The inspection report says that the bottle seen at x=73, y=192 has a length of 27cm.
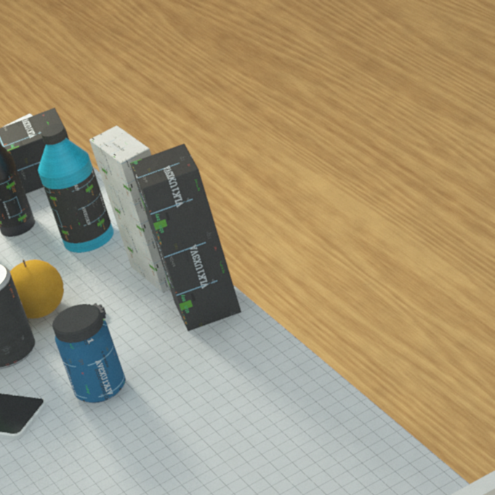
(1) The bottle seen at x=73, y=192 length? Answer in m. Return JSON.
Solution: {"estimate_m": 0.27}
